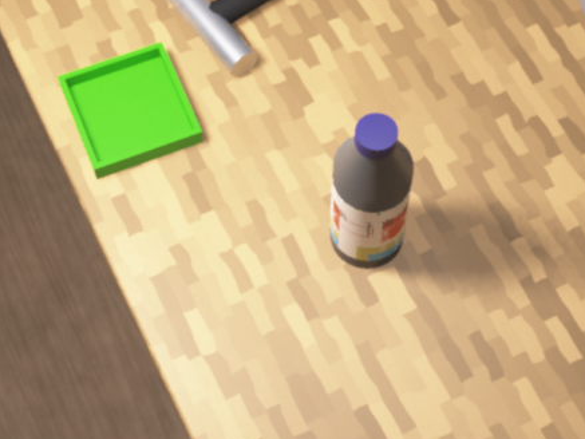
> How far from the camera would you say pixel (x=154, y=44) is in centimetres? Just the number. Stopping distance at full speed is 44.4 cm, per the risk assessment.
108.3
